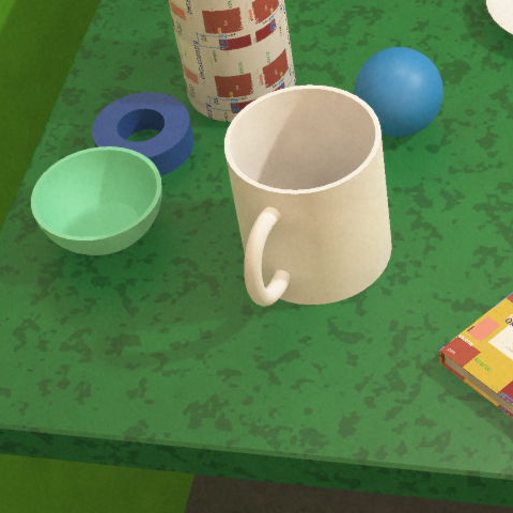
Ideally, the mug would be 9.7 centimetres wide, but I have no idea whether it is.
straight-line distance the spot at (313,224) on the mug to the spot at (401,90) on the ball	14.4 centimetres
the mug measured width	8.8 centimetres
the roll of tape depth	111 centimetres
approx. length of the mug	13 centimetres
